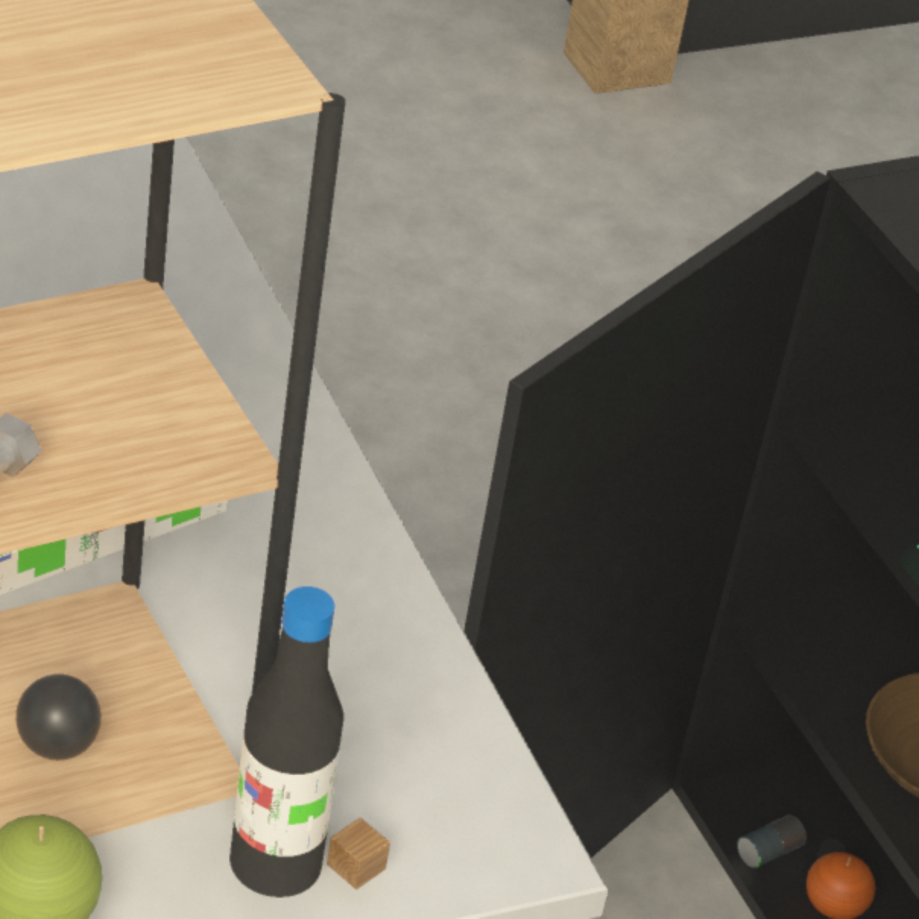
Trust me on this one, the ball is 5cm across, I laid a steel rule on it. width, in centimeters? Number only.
5
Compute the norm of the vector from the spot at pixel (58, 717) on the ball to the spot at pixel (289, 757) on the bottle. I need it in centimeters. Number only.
17
